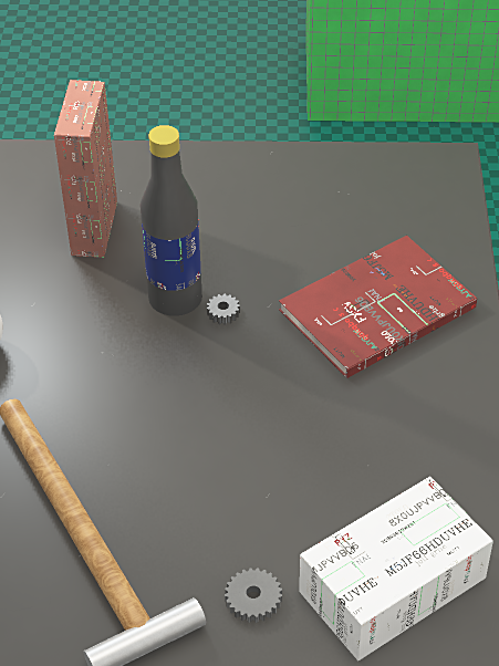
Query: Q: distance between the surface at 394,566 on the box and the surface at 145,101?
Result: about 1.84m
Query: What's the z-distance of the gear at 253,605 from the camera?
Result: about 1.33m
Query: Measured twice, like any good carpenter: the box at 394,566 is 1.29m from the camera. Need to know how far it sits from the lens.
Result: 1.29m
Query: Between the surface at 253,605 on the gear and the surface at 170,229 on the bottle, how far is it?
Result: about 0.41m
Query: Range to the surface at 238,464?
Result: about 1.45m
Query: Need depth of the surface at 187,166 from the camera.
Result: about 1.76m
